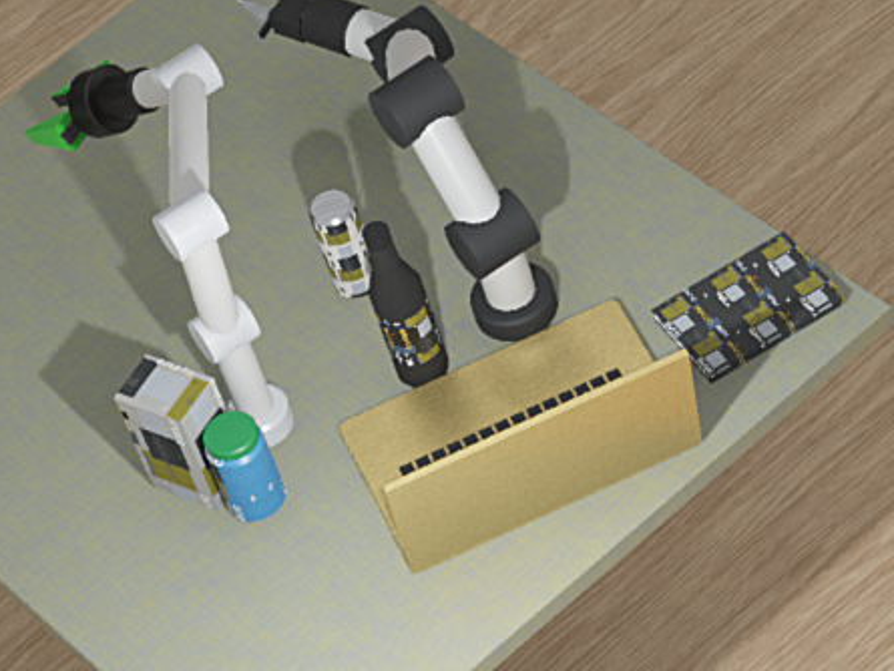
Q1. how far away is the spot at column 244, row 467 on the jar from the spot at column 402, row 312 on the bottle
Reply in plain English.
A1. The Euclidean distance from the spot at column 402, row 312 on the bottle to the spot at column 244, row 467 on the jar measures 0.8 ft.

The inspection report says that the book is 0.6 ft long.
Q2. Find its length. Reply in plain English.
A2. The true length of the book, not its pixel size, is 0.6 ft.

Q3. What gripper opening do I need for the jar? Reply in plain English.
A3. The width across the jar works out to 0.2 ft.

